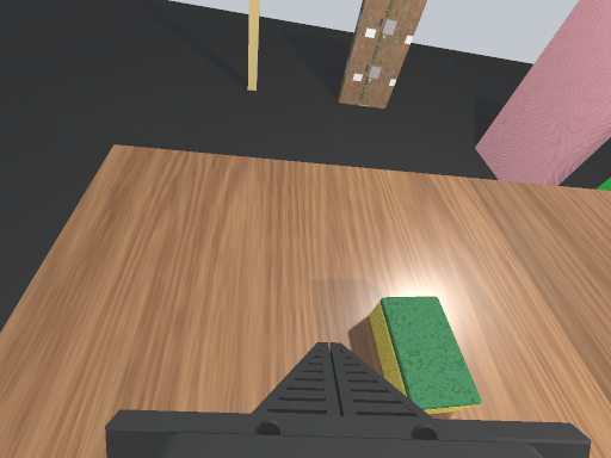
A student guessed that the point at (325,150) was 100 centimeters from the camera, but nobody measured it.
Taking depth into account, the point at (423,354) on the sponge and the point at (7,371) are 33 centimeters apart.
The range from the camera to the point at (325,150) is 206 centimeters.
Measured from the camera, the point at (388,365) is 26 centimeters away.
